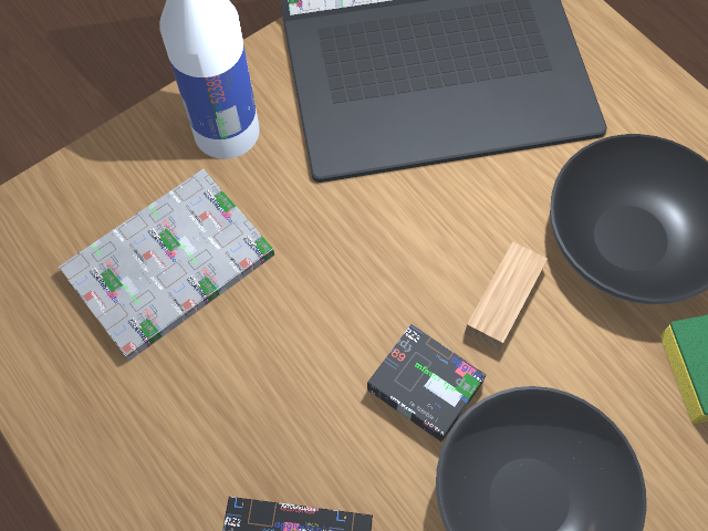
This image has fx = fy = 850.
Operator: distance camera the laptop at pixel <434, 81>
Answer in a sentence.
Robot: The distance from the camera to the laptop at pixel <434, 81> is 99.8 centimetres.
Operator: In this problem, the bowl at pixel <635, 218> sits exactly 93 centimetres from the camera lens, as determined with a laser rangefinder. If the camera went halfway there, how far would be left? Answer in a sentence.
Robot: That would be 46.5 centimetres.
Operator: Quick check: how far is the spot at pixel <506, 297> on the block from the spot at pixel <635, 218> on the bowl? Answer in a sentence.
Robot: As the crow flies, the spot at pixel <506, 297> on the block to the spot at pixel <635, 218> on the bowl is 18.5 centimetres.
